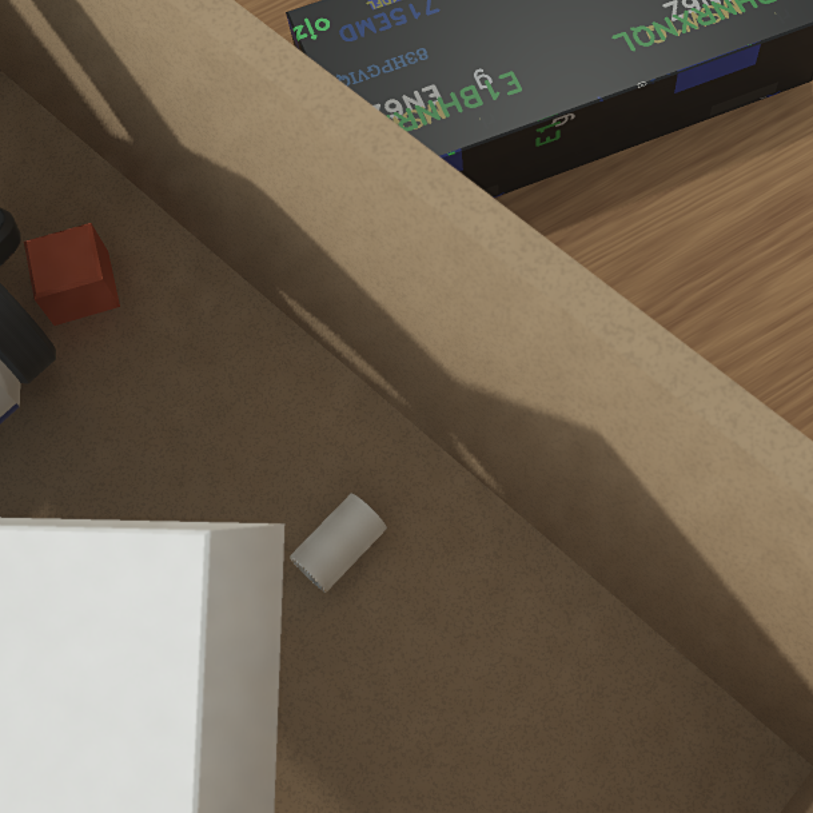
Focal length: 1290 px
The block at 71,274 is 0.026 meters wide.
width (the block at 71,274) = 0.026 meters
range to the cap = 0.398 meters
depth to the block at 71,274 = 0.433 meters
